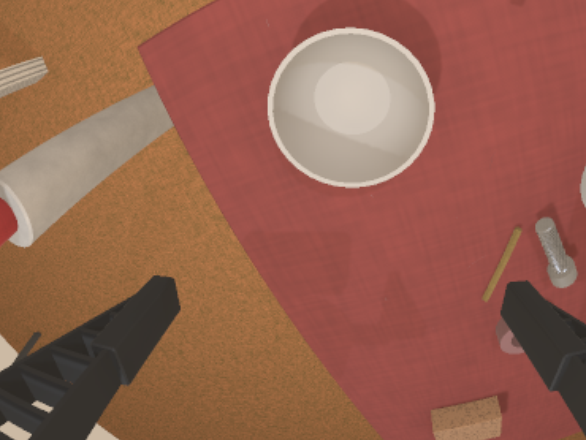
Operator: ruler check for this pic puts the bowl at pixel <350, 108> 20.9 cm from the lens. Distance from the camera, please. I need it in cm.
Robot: 20.9 cm.
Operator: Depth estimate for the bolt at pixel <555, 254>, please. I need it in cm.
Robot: About 22.2 cm.
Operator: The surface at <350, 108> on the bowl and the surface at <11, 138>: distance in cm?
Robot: About 194.3 cm.
